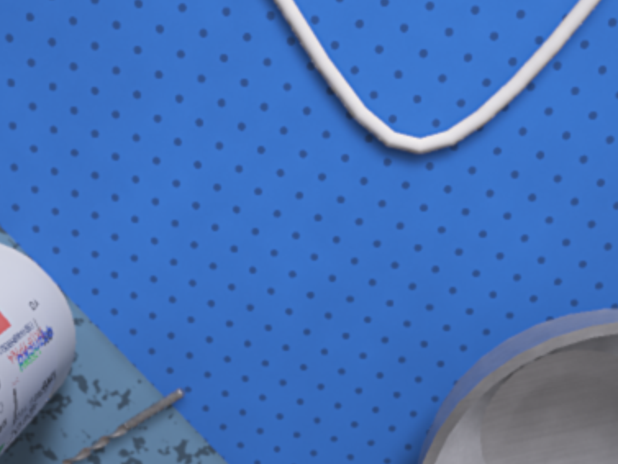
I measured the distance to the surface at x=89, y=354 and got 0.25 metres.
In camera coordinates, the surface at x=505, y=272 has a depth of 0.233 metres.
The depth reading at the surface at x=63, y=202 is 0.235 metres.
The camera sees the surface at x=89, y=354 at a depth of 0.25 metres.
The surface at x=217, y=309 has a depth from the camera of 0.242 metres.
